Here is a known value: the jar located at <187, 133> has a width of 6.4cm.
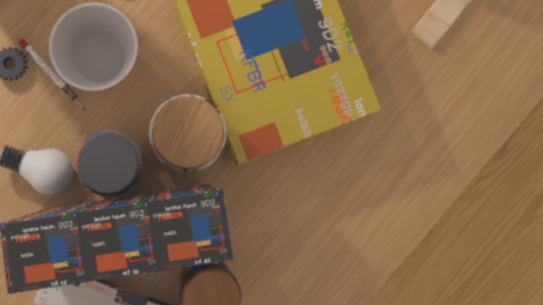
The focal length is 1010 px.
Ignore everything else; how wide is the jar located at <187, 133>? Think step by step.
Real size = 6.4 cm (as stated)
So the width is 6.4 cm.
